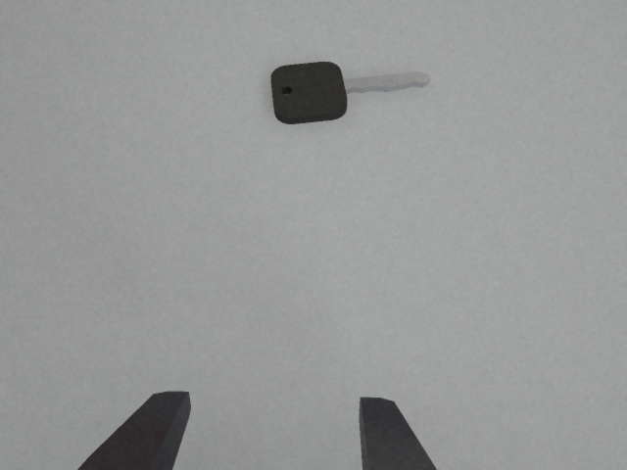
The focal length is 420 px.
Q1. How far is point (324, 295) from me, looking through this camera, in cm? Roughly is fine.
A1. 12 cm

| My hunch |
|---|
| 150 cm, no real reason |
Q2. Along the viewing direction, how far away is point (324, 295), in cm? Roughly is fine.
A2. 12 cm

